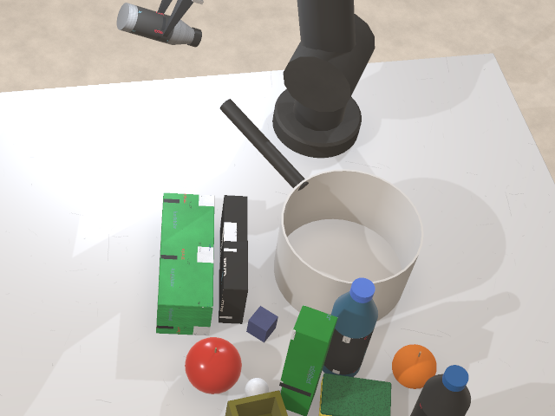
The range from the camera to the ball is 1.49 m.
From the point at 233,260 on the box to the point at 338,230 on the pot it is 0.22 m.
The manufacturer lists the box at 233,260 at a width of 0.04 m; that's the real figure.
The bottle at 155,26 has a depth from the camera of 1.86 m.
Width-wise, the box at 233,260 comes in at 0.04 m.
